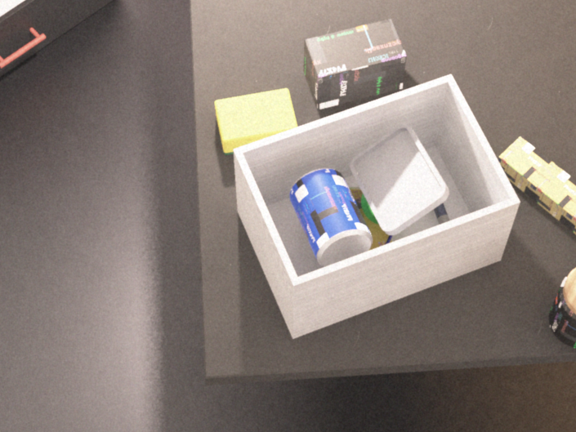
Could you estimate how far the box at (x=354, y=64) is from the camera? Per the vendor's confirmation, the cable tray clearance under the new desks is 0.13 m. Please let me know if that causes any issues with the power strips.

I'd say 1.85 m.

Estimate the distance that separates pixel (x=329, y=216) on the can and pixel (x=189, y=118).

That's roughly 1.12 m.

